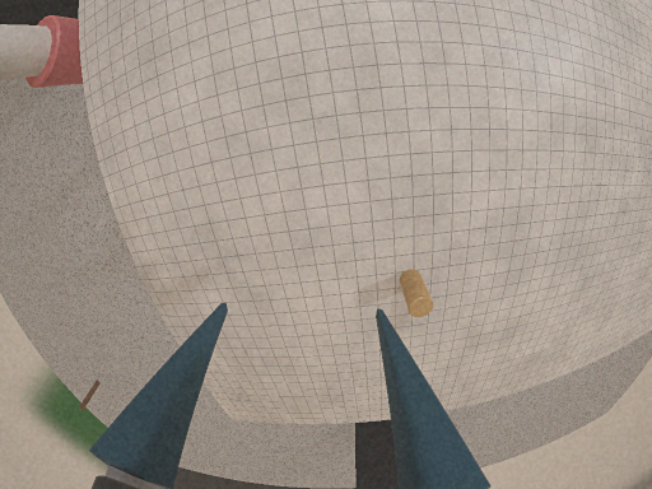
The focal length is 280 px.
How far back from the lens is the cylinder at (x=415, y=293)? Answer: 22.5cm
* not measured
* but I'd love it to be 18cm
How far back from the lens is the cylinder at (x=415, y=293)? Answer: 22.5cm
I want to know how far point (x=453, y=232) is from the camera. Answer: 23.9cm
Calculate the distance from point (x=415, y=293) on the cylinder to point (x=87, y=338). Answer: 280.6cm
